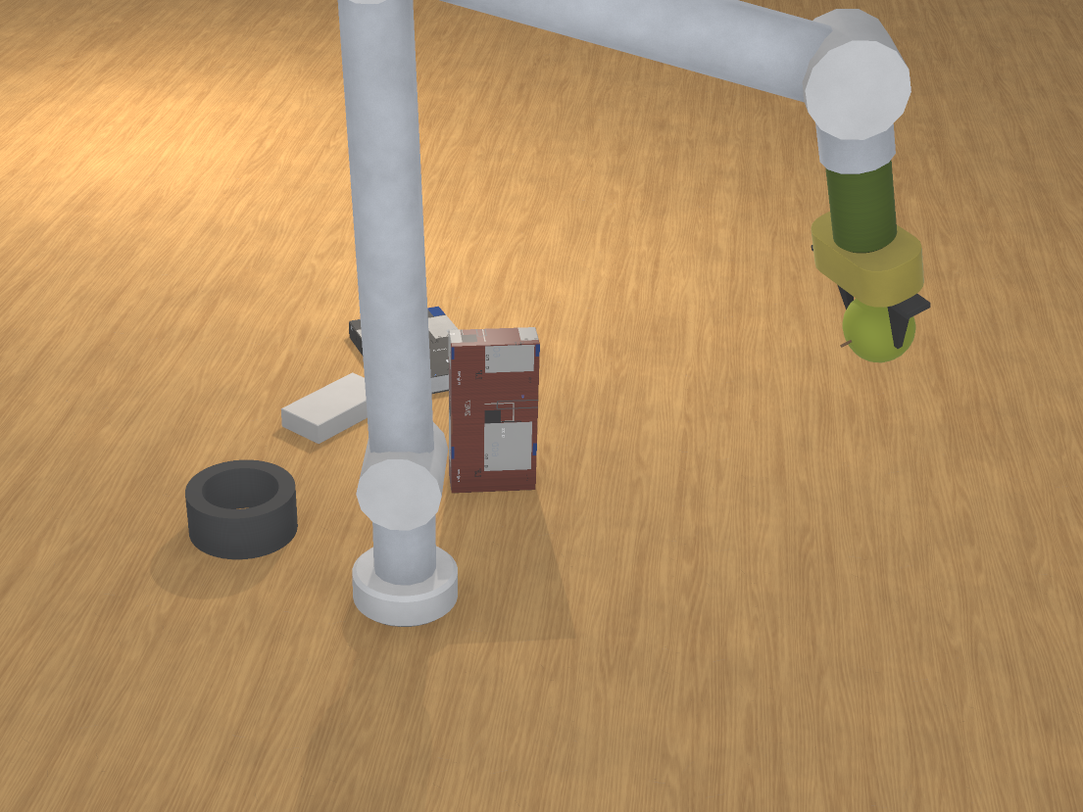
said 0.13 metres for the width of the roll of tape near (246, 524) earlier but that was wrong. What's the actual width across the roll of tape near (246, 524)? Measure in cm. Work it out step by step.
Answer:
Depth ≈ 157.7 cm
Edges: (187, 512), (296, 506)
Size in the image = √((296 - 187)² + (512 - 506)²) = 109 px
Focal length ≈ 1620 px
Real size = depth × size in the image / focal length = 157.7 × 109 / 1620 = 10.6 cm
